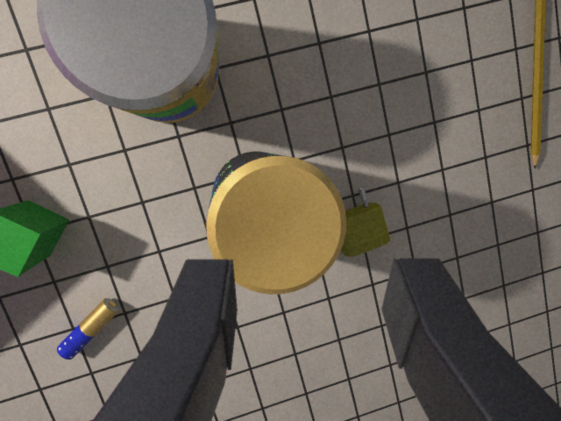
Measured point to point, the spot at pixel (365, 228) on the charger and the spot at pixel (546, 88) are 19.6 cm apart.
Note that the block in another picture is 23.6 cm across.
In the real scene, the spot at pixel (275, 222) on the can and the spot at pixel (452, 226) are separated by 21.1 cm, point to point.
